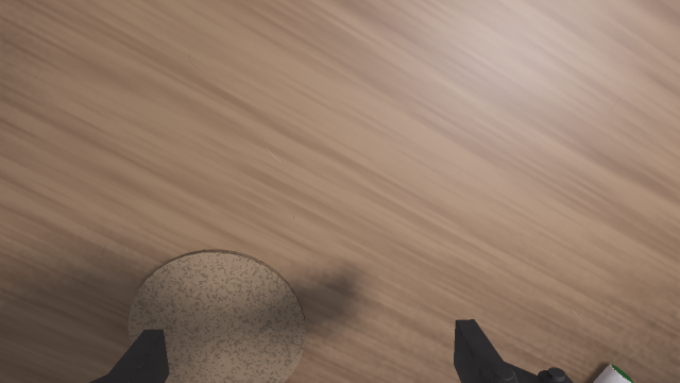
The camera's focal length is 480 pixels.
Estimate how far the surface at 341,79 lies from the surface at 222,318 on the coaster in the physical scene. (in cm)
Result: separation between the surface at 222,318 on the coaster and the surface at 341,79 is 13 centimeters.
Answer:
I'll go with the given 13 centimeters.
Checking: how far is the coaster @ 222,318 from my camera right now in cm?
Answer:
Depth: 24.1 centimeters.
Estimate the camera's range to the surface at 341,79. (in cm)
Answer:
The camera is 21.5 centimeters from the surface at 341,79.
